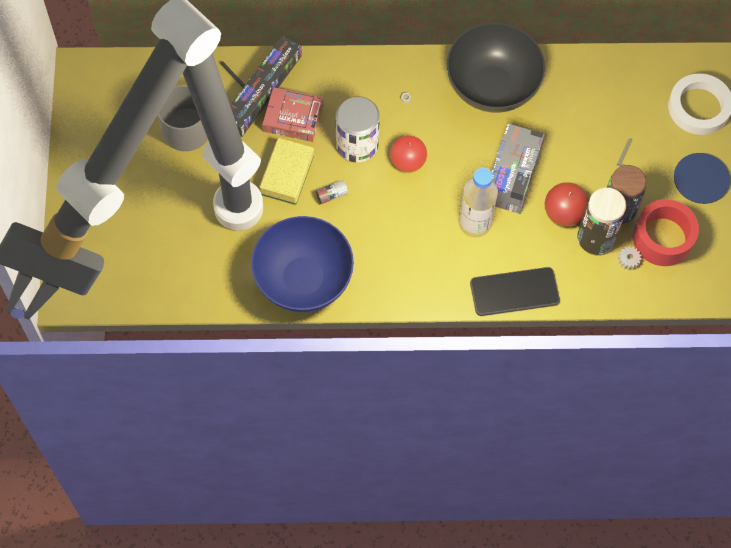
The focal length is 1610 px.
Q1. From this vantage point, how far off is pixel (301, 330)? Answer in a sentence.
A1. That's 3.44 m.

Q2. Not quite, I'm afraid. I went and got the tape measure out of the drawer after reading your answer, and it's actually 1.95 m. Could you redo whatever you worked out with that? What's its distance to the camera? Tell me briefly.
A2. 1.95 m, as you mentioned.

